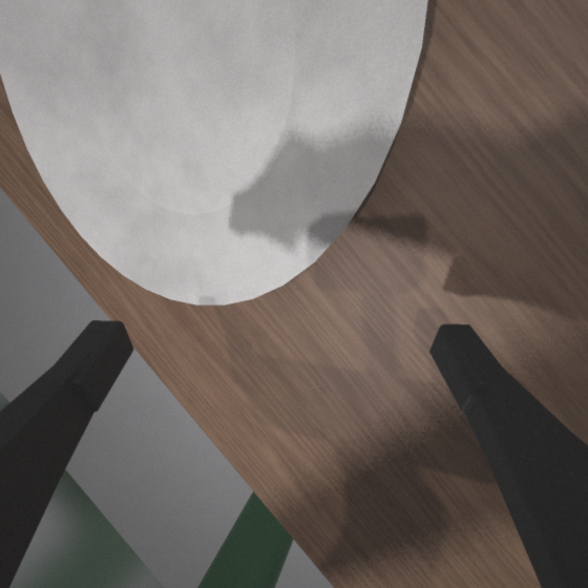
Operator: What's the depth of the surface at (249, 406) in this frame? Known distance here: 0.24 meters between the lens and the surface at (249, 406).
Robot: 0.24 meters
